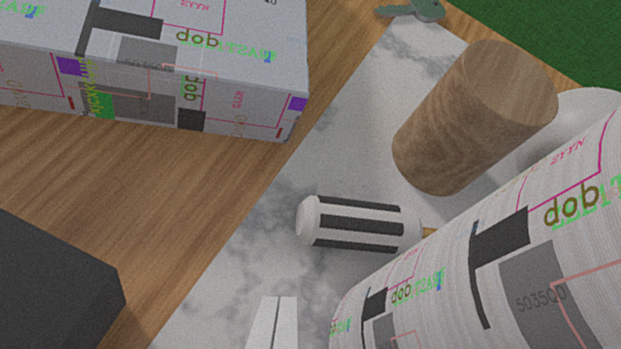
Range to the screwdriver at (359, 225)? The screwdriver at (359, 225) sits 6.1 in from the camera.
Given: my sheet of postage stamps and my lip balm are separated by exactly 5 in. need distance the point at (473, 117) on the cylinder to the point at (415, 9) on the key The straight-line distance between the point at (473, 117) on the cylinder and the point at (415, 9) on the key is 4.9 in.
